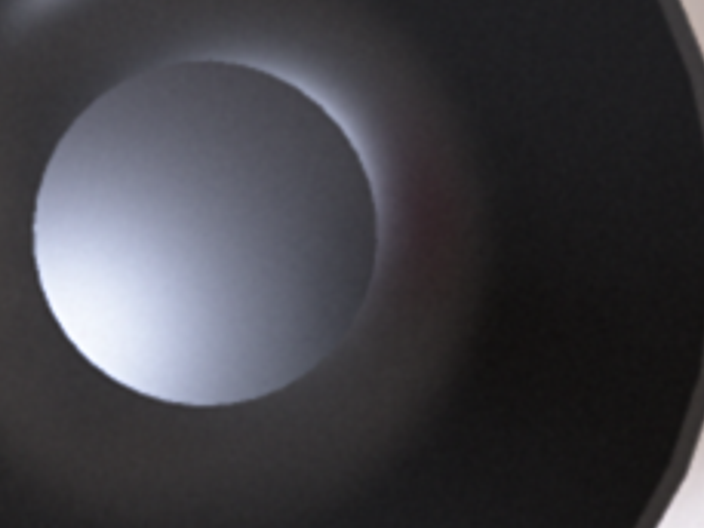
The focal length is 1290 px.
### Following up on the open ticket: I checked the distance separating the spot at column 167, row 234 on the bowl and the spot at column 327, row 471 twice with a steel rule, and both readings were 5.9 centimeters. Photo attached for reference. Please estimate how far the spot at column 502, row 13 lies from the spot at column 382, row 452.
about 8.9 centimeters

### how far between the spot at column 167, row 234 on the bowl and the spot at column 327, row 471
5.9 centimeters

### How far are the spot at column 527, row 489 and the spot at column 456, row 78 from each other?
about 8 centimeters

